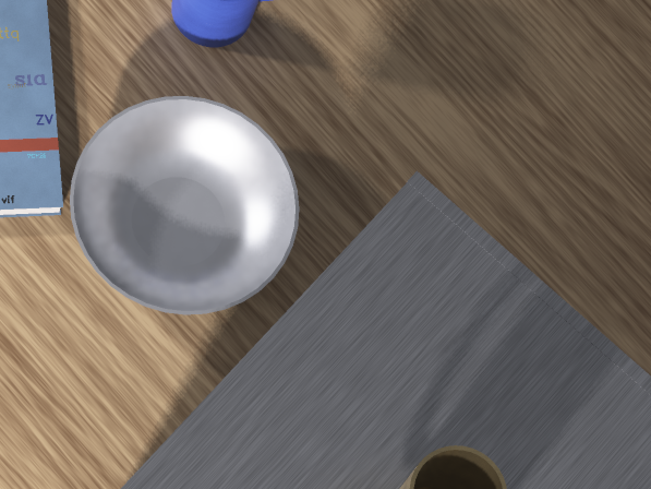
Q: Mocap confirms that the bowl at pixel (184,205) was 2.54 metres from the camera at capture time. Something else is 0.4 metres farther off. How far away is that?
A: That would be 2.94 metres.
